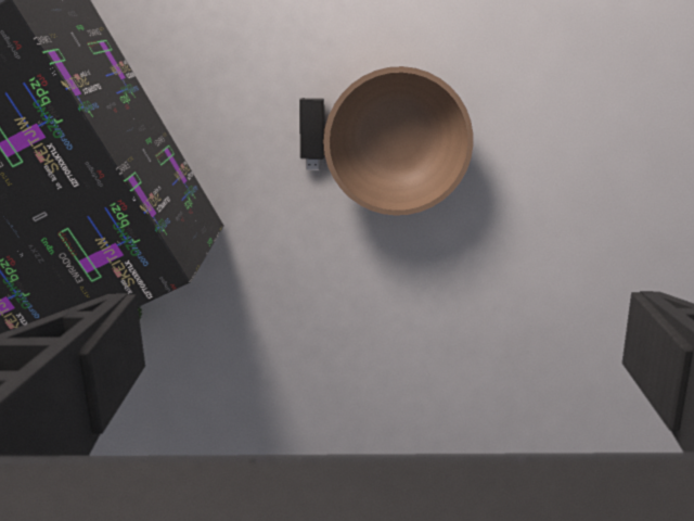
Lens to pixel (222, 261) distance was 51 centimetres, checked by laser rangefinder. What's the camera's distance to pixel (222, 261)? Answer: 51 centimetres
